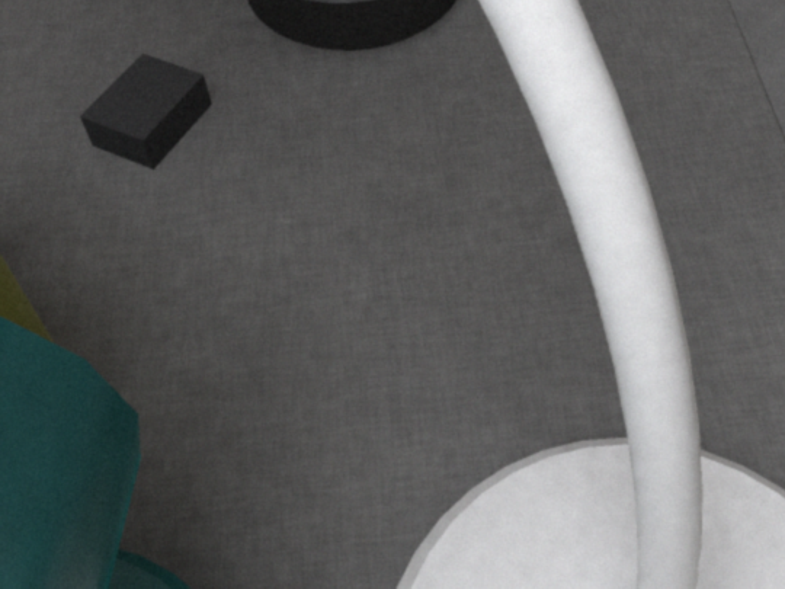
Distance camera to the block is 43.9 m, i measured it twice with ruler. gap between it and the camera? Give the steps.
43.9 m can't be right, so I'll go by the picture.
Physical size ≈ 4.8 cm
Edge pixels: (108, 151), (184, 67)
Size in pixels = √((184 - 108)² + (151 - 67)²) = 113 px
Focal length ≈ 1030 px
Distance = focal length × physical size / size in pixels = 1030 × 4.8 / 113 = 43.8 cm
